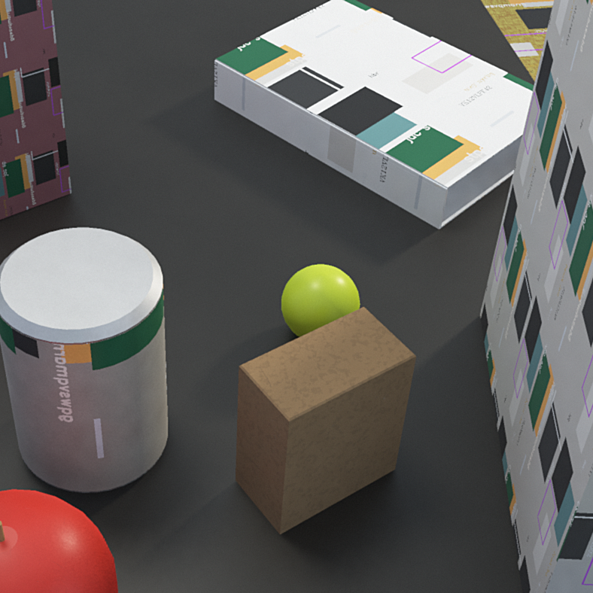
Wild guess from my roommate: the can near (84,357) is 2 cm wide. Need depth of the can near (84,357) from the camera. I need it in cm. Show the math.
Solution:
Real span ≈ 7.1 cm
Edge pixels: (4, 363), (165, 357)
Span in pixels = √((165 − 4)² + (363 − 357)²) = 161 px
Focal length ≈ 1110 px
Depth = focal length × real span ÷ span in pixels = 1110 × 7.1 ÷ 161 = 49.0 cm
